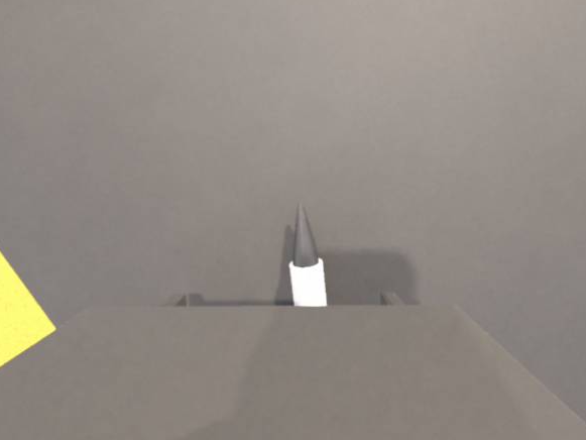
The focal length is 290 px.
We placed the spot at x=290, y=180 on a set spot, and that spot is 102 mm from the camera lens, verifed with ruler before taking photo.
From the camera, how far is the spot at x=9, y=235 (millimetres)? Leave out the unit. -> 115
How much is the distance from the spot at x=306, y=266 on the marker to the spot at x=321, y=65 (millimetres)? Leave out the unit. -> 66
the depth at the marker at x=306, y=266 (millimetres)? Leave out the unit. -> 97
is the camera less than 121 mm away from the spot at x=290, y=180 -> Yep
